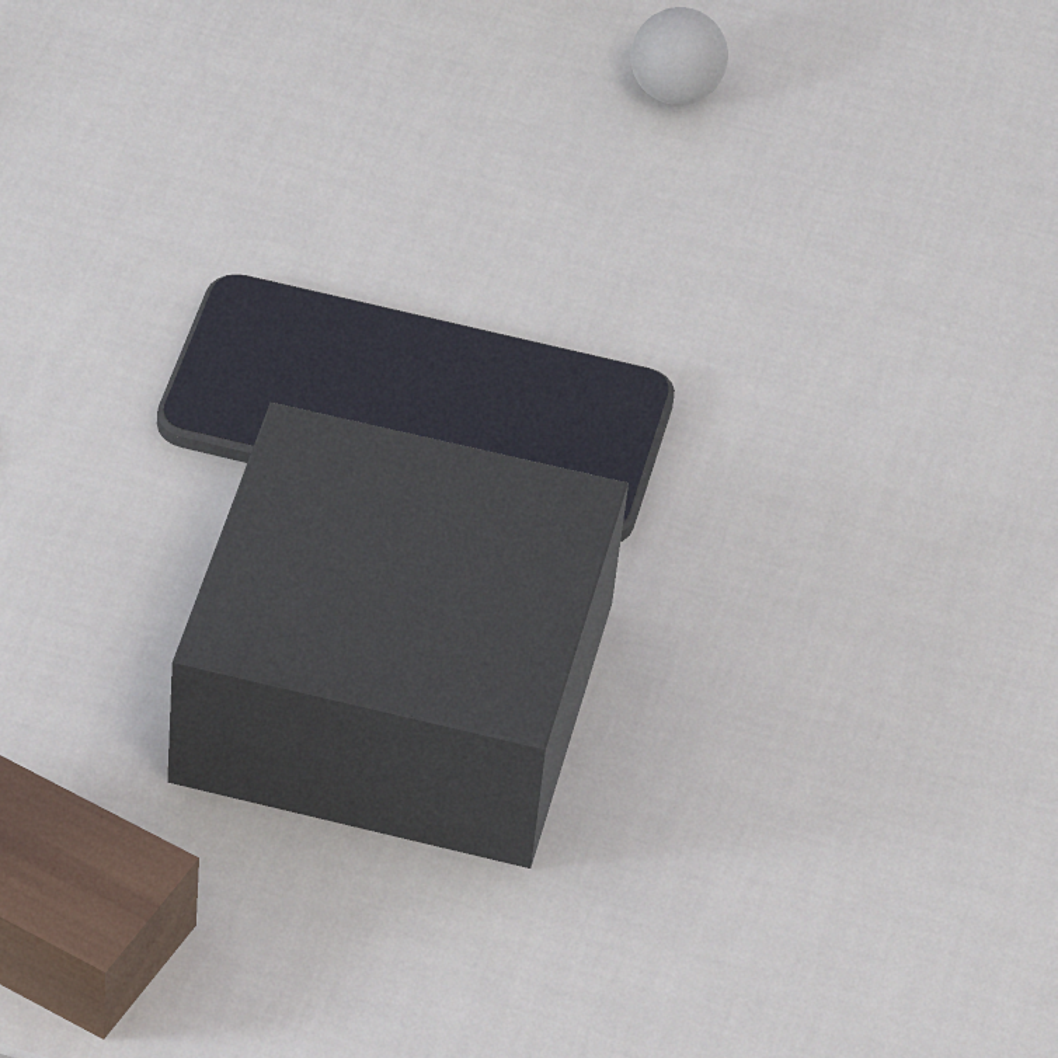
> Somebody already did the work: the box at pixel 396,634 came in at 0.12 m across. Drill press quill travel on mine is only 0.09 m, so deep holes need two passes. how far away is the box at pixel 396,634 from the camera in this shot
Around 1.53 m
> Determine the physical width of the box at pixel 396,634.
0.12 m
